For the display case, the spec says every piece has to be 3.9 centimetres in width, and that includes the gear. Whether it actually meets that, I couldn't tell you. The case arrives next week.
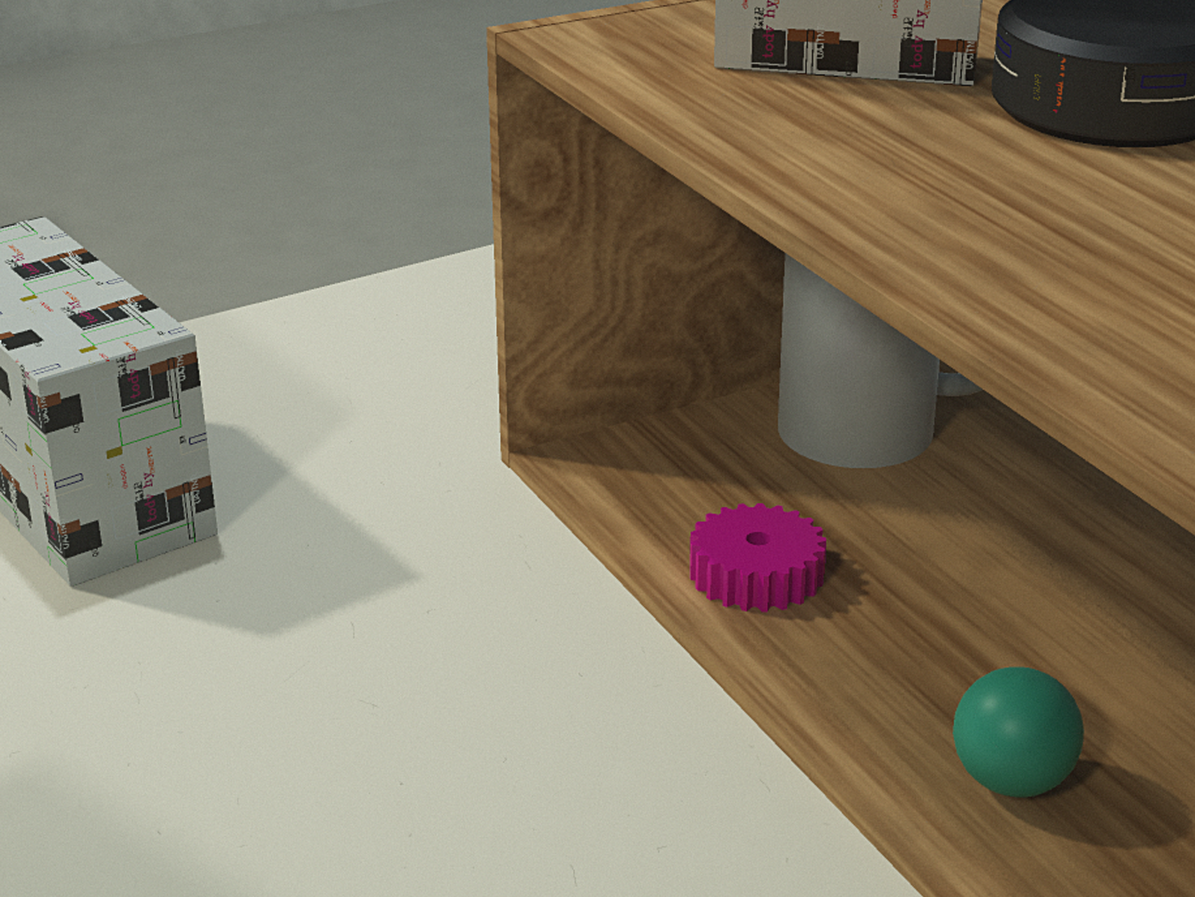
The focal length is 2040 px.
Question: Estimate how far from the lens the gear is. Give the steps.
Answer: Actual span ≈ 5.1 cm
Endpoints: (691, 554), (824, 561)
Apparent span = sqrt((824 - 691)^2 + (561 - 554)^2) = 133 px
Depth = focal length * actual span / apparent span = 2040 * 5.1 / 133 = 78.2 cm
